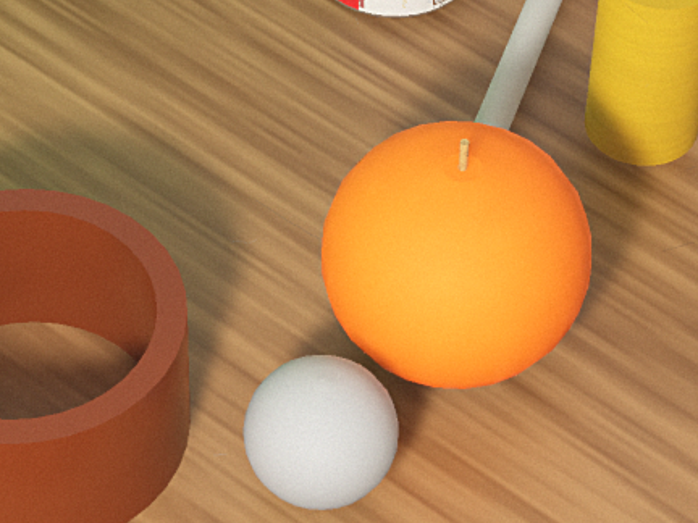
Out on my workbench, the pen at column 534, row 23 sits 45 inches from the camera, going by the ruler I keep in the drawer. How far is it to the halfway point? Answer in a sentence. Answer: That comes to 22.5 inches.
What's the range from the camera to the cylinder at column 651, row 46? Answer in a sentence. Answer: The depth is 42 inches.
